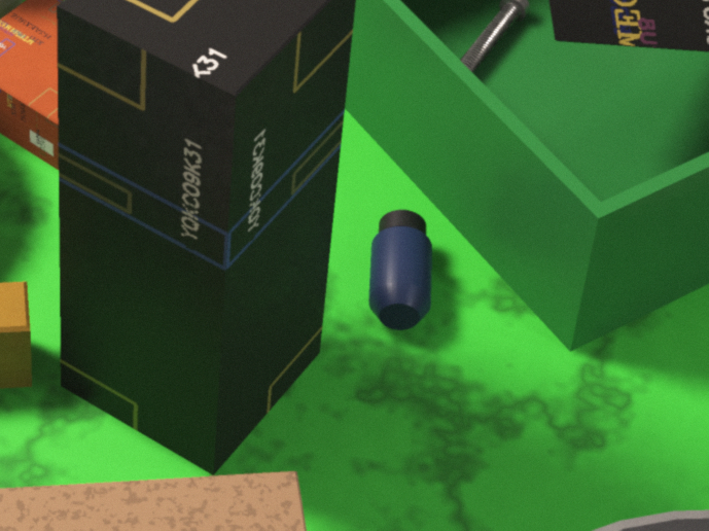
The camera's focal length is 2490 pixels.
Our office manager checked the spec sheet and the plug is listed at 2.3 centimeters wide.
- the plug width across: 2.3 centimeters
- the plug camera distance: 94.6 centimeters
